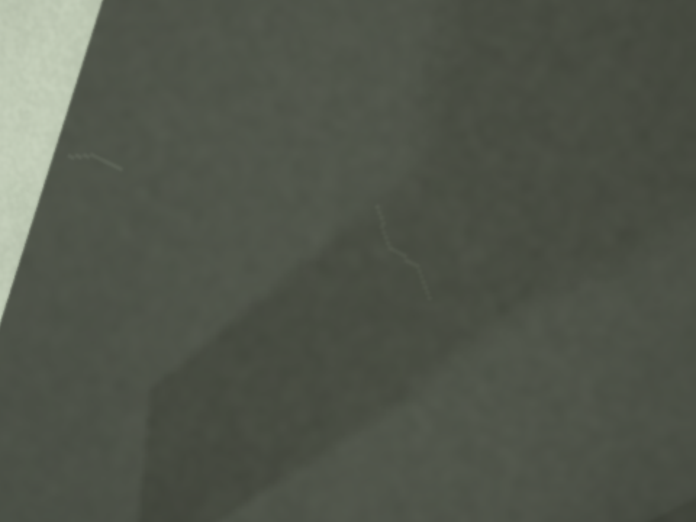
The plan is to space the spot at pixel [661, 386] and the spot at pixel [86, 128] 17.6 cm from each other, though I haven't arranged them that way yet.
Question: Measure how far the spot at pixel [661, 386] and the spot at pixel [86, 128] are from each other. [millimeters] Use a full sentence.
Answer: In the real scene, the spot at pixel [661, 386] and the spot at pixel [86, 128] are separated by 66 millimeters, point to point.

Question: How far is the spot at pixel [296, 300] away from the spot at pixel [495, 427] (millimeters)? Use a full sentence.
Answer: Measured point to point, the spot at pixel [296, 300] and the spot at pixel [495, 427] are 25 millimeters apart.

